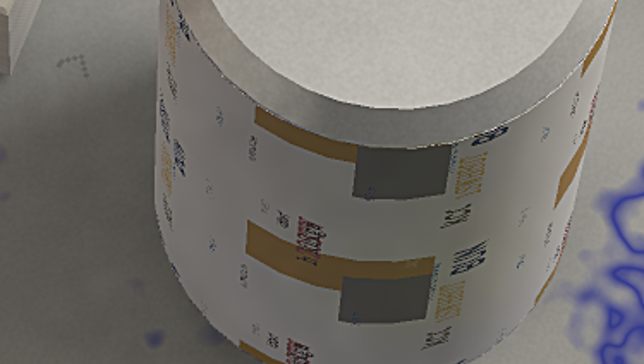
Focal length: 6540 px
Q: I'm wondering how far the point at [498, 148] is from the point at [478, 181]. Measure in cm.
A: 1.1 centimeters
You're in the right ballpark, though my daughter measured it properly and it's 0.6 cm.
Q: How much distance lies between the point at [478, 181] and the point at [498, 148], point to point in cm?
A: 0.6 centimeters
